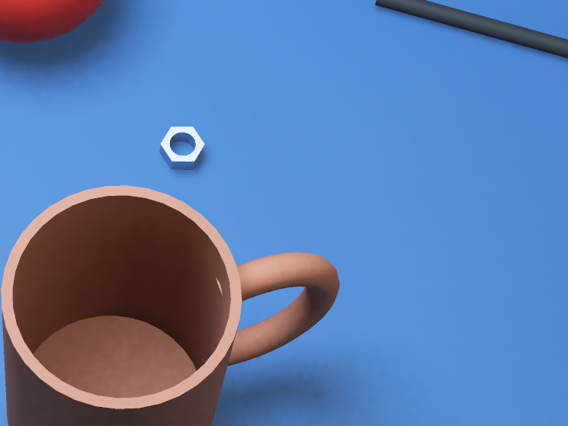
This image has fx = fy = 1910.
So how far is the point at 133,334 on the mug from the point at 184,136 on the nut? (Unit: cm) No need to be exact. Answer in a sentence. I get 7cm.
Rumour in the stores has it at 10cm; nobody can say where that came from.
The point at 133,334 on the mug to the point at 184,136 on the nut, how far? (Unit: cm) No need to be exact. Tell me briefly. 7cm or so.
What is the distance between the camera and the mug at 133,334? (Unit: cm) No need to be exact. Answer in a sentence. Its depth is about 61cm.
